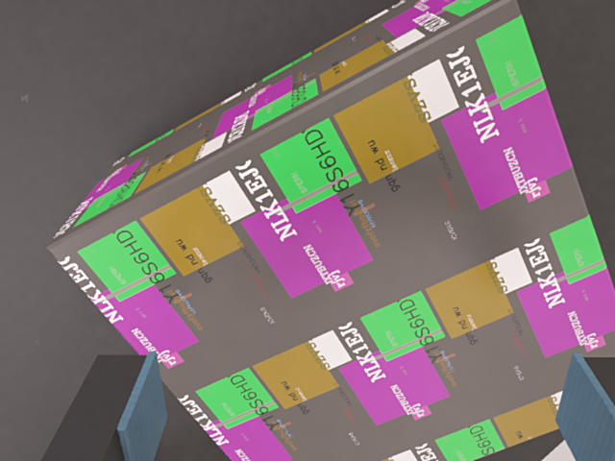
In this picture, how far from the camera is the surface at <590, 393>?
In camera coordinates, the surface at <590, 393> has a depth of 110 millimetres.
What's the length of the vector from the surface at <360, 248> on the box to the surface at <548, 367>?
Going straight from the surface at <360, 248> on the box to the surface at <548, 367> covers 67 millimetres.
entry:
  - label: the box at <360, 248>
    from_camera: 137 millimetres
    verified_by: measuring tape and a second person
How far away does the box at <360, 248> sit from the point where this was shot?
The camera is separated from the box at <360, 248> by 137 millimetres.
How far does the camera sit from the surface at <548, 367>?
The depth at the surface at <548, 367> is 156 millimetres.
